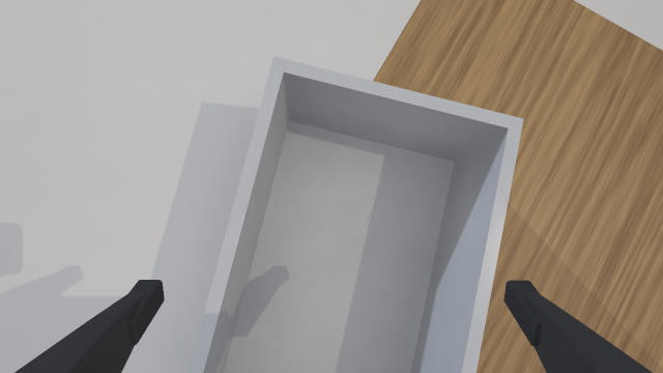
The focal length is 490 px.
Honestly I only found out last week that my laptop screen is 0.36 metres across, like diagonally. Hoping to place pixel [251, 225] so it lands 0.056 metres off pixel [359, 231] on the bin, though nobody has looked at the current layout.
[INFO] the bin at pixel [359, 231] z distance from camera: 0.275 metres
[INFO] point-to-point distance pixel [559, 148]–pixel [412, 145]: 0.094 metres
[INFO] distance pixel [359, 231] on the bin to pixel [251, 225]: 0.074 metres
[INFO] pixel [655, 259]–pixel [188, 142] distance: 0.281 metres
